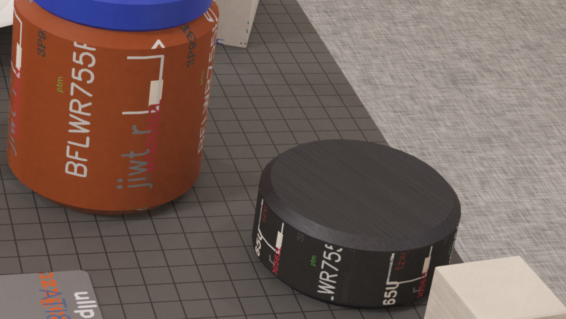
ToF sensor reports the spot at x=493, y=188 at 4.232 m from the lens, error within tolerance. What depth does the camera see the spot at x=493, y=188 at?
4.232 m.
